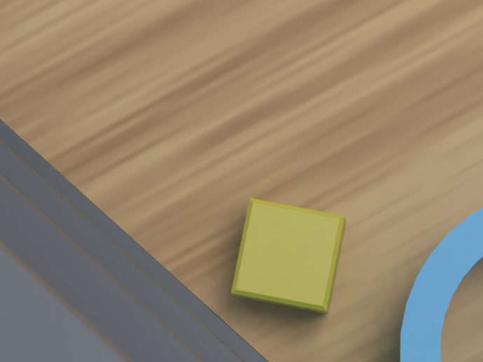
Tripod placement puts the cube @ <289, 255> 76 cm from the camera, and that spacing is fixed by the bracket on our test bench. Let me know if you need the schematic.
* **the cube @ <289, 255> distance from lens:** 76 cm
